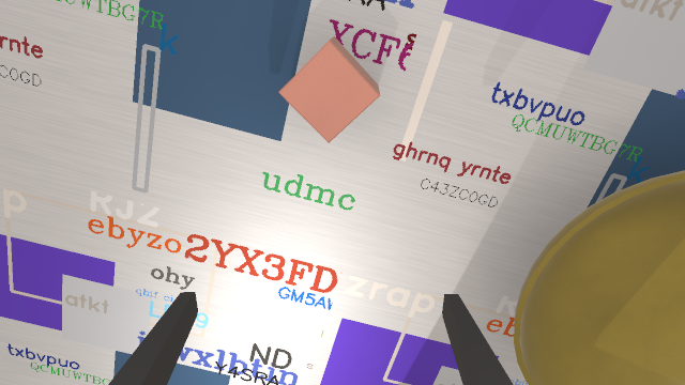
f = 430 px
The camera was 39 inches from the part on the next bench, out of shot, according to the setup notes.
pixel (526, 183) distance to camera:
9 inches
